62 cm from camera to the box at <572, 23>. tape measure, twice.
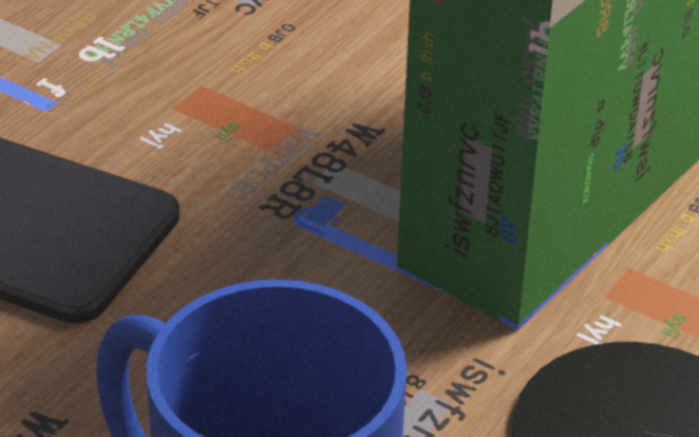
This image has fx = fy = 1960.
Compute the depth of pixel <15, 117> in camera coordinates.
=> Approx. 78 cm.
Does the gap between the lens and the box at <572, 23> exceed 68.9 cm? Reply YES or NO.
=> NO.
